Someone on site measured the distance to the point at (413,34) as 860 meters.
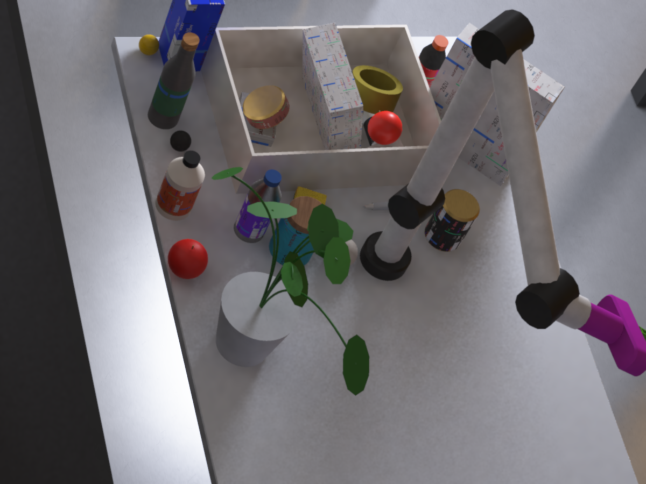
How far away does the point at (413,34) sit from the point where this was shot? It looks closer to 5.1 meters, so I'd double-check that 860 meters.
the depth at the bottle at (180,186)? Approximately 3.31 meters.
